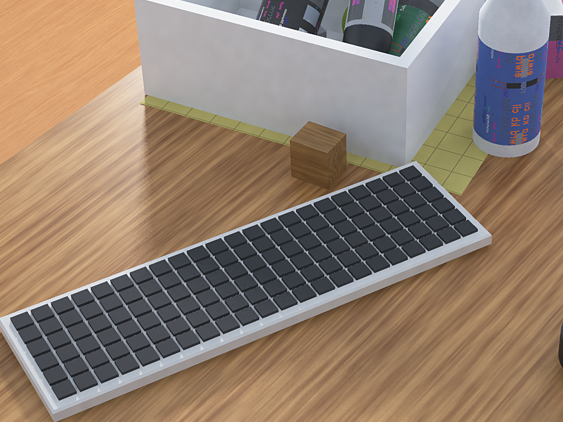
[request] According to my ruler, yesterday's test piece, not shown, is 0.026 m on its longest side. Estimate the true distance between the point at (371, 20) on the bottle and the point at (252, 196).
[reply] 0.21 m
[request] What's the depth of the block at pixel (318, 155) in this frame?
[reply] 1.47 m
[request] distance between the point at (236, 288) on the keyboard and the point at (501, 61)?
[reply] 0.33 m
